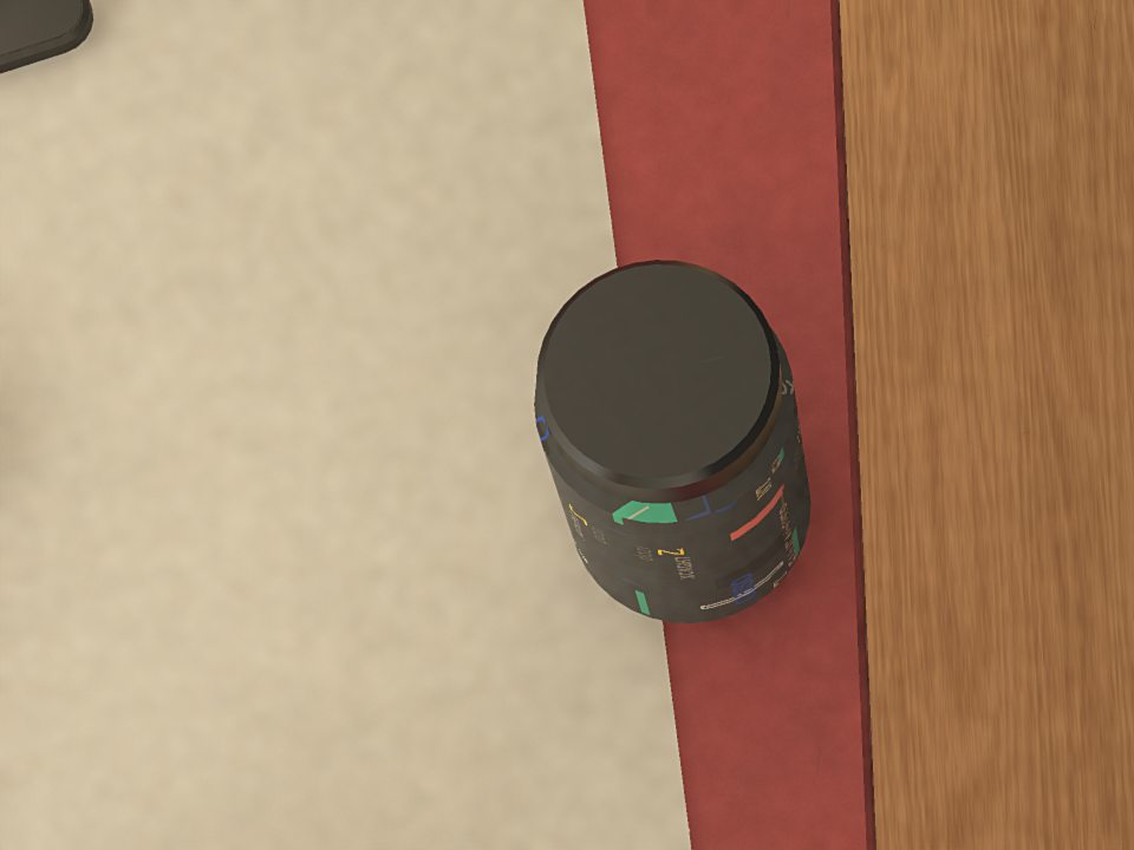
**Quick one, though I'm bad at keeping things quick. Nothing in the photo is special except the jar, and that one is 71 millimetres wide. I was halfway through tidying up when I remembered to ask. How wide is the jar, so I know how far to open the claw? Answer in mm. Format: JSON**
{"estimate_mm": 71}

